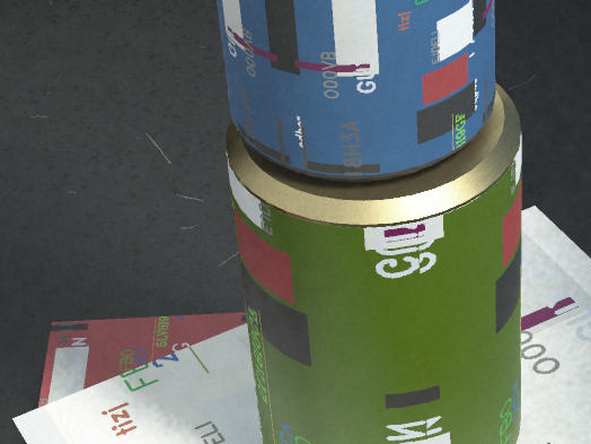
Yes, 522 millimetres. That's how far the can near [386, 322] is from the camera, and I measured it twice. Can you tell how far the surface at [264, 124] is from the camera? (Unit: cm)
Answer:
50.3 cm
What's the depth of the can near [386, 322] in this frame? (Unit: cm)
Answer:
52.2 cm
